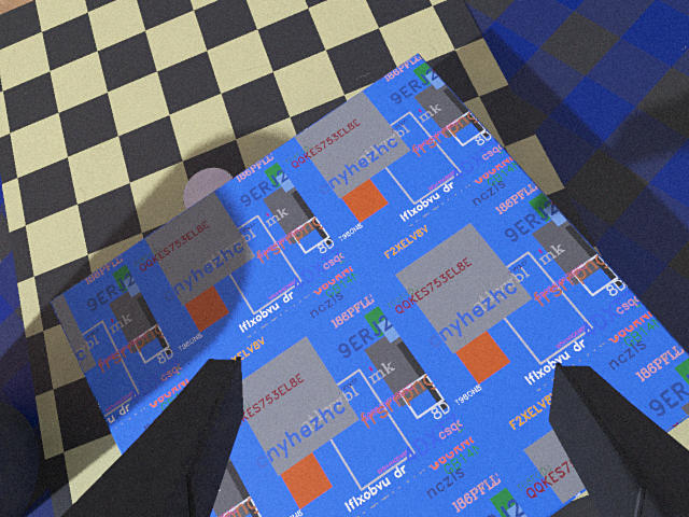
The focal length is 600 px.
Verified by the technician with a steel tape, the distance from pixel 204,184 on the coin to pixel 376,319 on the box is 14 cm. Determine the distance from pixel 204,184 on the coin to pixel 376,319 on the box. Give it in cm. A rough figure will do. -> 14 cm
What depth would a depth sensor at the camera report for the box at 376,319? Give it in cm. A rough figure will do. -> 27 cm
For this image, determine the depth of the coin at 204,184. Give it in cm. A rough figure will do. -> 35 cm
